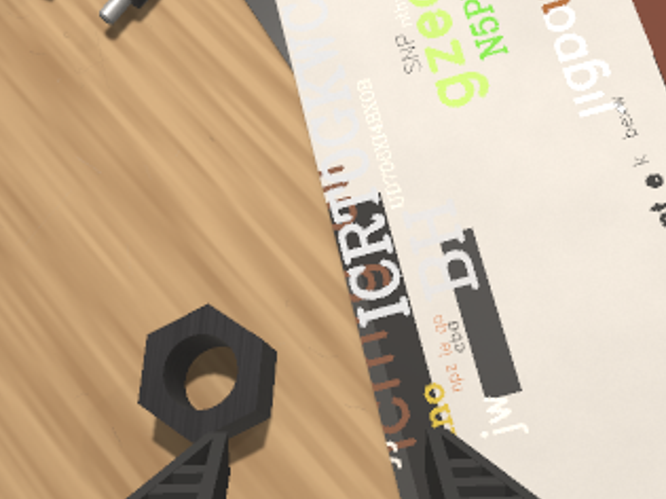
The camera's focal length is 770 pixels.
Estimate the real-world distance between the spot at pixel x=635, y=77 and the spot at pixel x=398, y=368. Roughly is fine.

About 11 cm.

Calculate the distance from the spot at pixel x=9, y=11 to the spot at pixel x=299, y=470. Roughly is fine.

About 18 cm.

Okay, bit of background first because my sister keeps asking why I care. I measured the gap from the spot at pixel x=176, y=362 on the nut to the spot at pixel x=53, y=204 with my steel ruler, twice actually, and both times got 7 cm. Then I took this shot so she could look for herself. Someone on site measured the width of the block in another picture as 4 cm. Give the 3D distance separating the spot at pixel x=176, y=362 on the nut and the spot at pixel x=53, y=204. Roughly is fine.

7 cm.

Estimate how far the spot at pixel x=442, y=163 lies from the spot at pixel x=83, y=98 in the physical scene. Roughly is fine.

About 12 cm.

